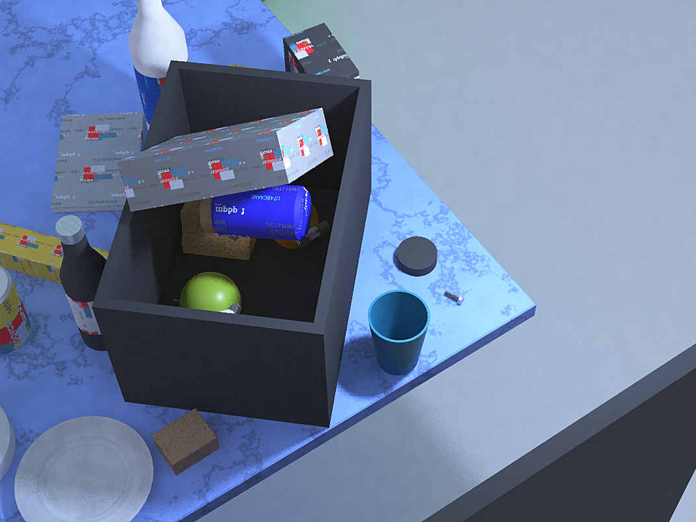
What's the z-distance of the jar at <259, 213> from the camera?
approx. 4.7 ft
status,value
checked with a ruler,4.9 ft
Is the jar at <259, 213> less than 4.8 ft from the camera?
no
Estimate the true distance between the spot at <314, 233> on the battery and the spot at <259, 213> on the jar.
approx. 0.6 ft
